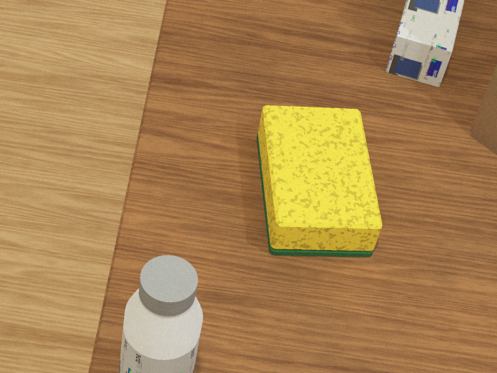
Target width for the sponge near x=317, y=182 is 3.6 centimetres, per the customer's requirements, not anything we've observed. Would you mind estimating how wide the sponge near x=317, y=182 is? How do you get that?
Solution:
Depth: about 77.0 cm
Edge pixels: (262, 187), (372, 175)
Apparent size = sqrt((372 - 262)^2 + (187 - 175)^2) = 111 px
Focal length: about 1140 px
True size = depth * apparent size / focal length = 77.0 * 111 / 1140 = 7.5 cm
